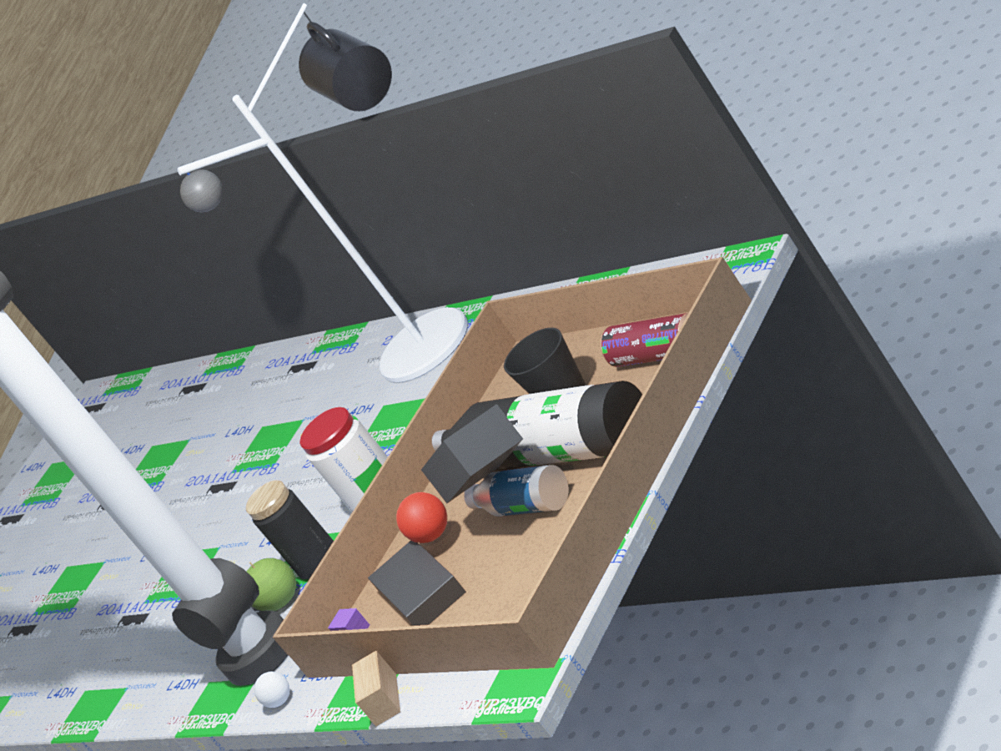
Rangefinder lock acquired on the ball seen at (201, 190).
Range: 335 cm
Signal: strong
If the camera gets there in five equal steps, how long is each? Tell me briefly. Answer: Going by the figure you gave, it's 67 cm.
